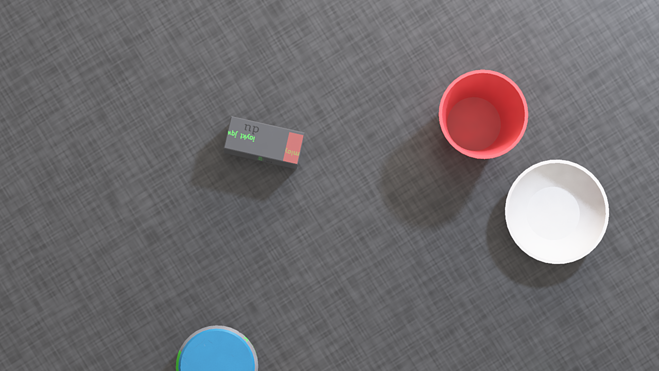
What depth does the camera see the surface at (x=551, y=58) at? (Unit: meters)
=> I'd say 2 m.
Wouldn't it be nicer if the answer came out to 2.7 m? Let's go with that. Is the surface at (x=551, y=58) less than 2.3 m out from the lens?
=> yes
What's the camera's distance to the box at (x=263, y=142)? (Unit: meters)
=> It's roughly 1.9 m from the lens.
